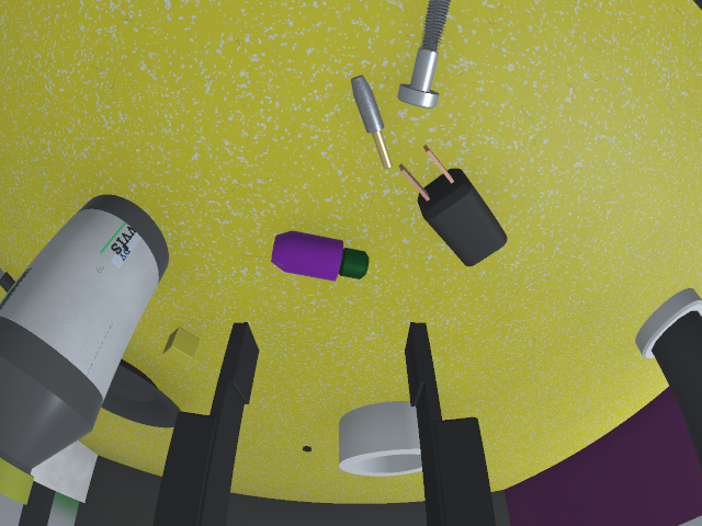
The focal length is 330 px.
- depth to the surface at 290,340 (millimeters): 217
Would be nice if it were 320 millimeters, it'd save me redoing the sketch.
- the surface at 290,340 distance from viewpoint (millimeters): 217
